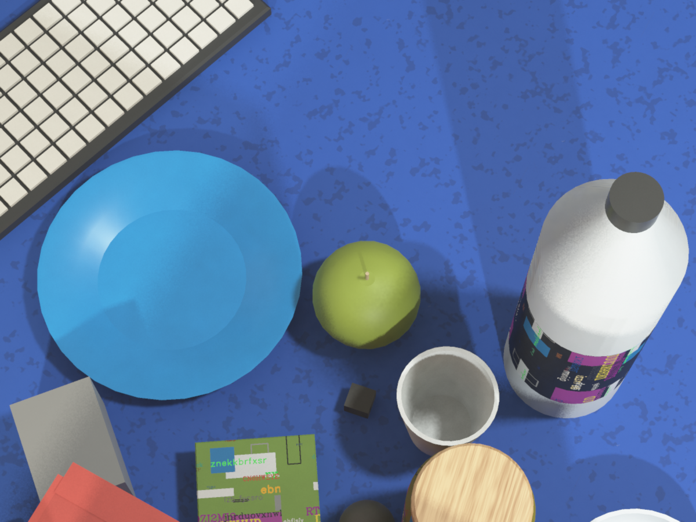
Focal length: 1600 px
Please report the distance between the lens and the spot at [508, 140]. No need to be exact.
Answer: 123 centimetres
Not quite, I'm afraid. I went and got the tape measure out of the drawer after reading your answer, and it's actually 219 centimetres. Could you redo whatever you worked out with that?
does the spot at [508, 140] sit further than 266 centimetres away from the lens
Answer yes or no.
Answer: No
